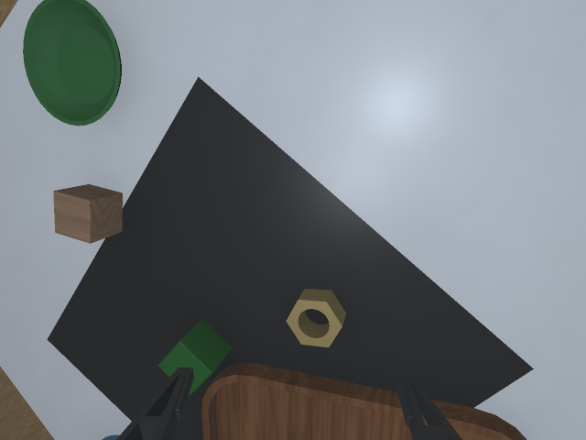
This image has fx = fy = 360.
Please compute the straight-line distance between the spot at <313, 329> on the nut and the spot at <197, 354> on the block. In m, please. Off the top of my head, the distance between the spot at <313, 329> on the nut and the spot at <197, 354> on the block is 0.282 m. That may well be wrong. 0.083 meters
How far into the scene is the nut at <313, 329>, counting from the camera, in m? 0.239 meters
